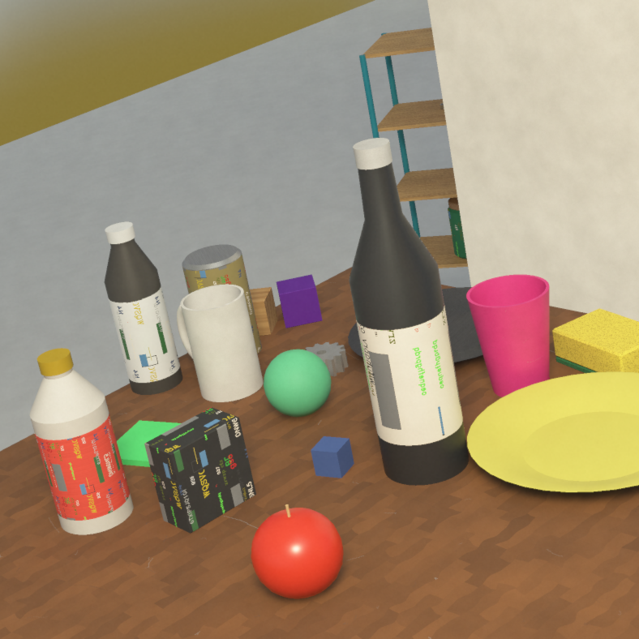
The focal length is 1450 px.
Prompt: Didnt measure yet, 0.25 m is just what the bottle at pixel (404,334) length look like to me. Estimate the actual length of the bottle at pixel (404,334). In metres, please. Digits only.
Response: 0.31

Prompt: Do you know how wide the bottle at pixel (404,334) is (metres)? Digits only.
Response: 0.07

